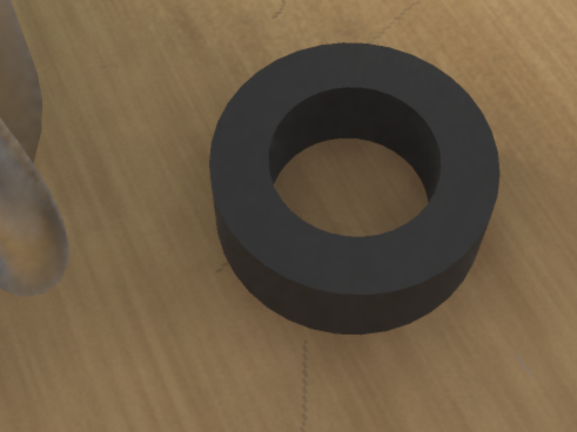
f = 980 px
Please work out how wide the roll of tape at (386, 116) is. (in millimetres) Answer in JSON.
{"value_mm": 52}

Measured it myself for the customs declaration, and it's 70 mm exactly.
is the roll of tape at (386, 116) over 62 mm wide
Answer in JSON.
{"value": true}

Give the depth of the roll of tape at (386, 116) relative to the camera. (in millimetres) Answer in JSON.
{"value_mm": 264}

